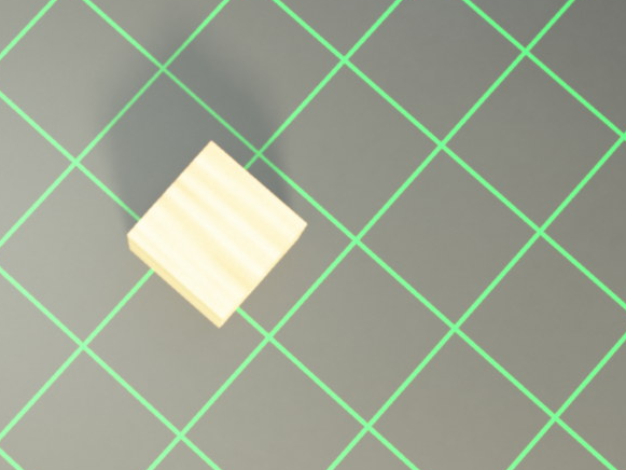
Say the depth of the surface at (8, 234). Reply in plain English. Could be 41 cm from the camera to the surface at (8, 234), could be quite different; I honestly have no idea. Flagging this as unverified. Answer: Roughly 46 cm from the viewpoint.
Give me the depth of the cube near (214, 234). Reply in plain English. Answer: About 43 cm from the camera.
